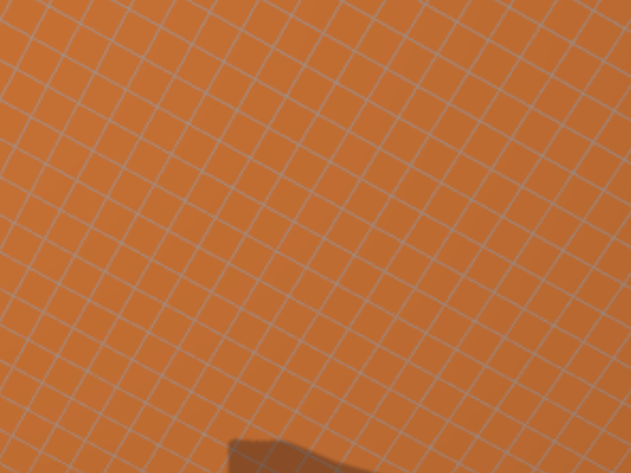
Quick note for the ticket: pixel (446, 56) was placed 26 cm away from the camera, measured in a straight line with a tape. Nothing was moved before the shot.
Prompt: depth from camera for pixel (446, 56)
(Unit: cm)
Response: 26 cm

